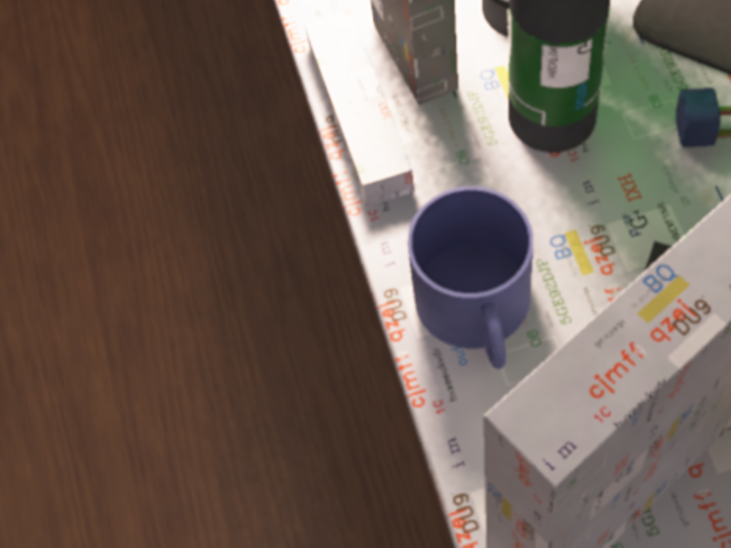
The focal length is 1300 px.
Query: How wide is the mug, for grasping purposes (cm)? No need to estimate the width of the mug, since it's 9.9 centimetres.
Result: 9.9 centimetres
